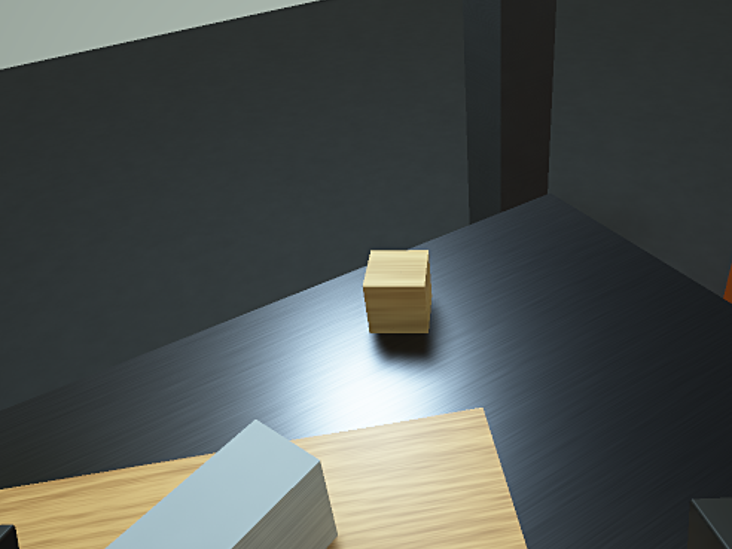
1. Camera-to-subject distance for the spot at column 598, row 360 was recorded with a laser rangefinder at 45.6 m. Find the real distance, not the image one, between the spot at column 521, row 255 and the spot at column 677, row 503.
~24.9 centimetres
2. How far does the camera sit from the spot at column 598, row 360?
Roughly 45.6 centimetres. The 45.6 m figure must have the wrong number or unit.
